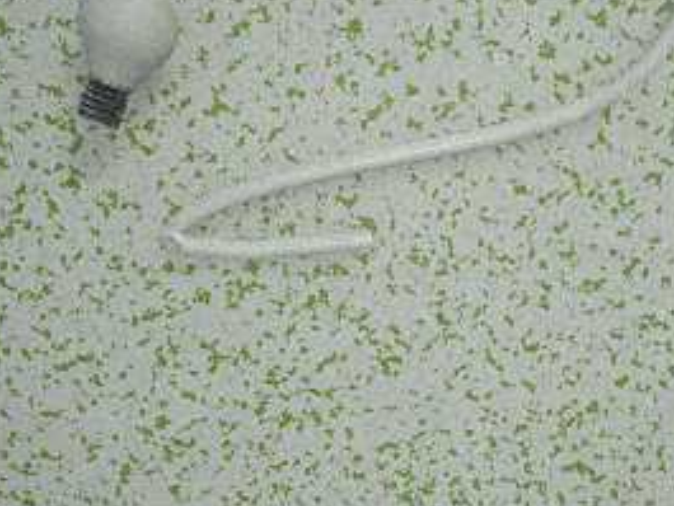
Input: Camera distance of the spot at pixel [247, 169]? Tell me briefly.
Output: Estimated at 22.2 cm.
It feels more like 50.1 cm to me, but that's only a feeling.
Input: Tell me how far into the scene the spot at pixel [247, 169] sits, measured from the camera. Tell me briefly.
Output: 22.2 cm, roughly.
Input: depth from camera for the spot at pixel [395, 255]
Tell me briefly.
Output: Looks like 22.4 cm.
